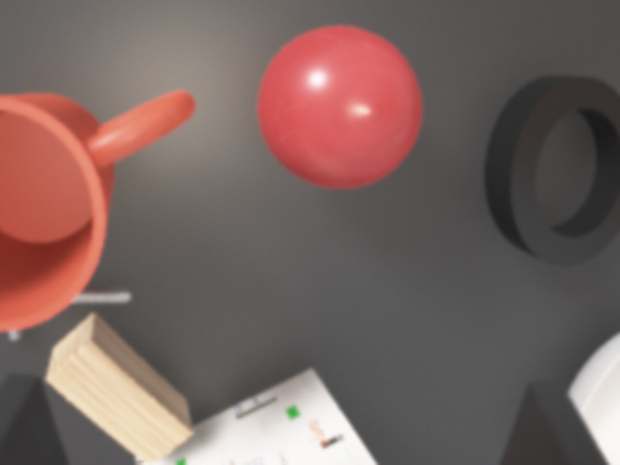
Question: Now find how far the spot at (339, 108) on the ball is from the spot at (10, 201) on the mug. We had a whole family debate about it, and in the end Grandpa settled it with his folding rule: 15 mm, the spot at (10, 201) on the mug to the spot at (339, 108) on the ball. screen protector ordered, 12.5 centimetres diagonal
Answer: Roughly 14.6 centimetres. The 15 mm figure must have the wrong number or unit.

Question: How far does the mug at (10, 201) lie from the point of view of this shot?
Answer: 20.9 centimetres.

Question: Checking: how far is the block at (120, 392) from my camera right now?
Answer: 22 centimetres.

